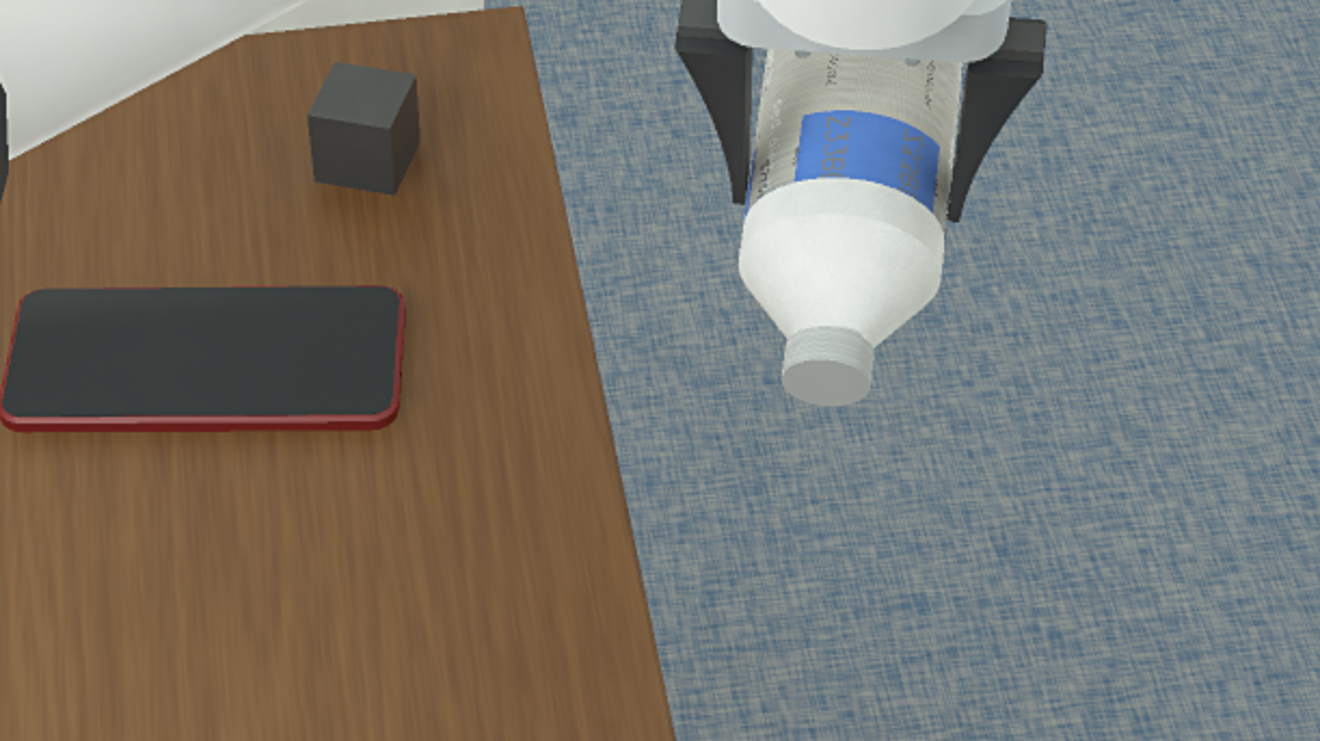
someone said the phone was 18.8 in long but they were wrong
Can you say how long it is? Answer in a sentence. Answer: The overall length of the phone works out to 6 in.
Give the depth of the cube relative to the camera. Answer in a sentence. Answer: Relative to the camera, the cube sits at a depth of 42.3 in.
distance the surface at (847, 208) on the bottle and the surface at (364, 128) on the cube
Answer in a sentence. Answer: The segment joining the surface at (847, 208) on the bottle and the surface at (364, 128) on the cube has a length of 10.1 in.
